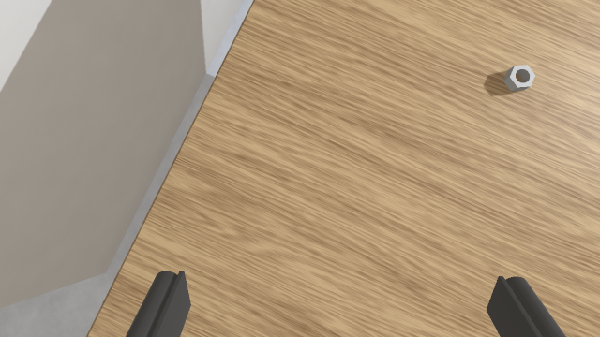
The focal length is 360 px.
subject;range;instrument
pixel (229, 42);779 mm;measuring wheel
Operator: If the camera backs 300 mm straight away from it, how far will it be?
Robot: 1079 mm.
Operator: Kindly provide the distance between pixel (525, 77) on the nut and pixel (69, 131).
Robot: 485 mm.
